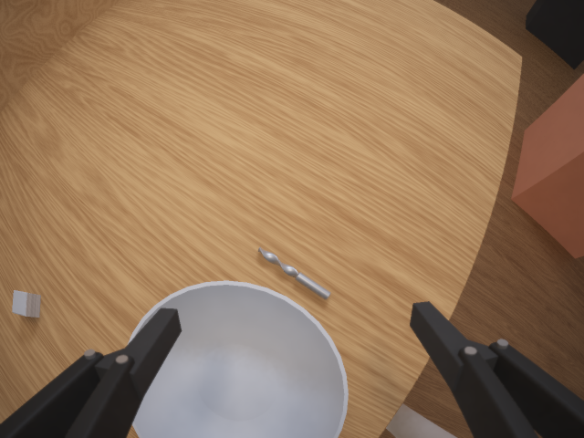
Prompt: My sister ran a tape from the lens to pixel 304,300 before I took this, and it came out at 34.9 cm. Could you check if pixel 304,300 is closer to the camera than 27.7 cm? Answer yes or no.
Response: no

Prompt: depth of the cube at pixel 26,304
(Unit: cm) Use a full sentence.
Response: The cube at pixel 26,304 is at a depth of 29.2 cm.

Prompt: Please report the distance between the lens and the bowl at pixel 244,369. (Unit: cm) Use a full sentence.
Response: Measured from the camera, the bowl at pixel 244,369 is 31.5 cm away.

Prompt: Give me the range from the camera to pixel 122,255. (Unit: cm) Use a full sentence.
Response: Pixel 122,255 has a depth from the camera of 35.5 cm.

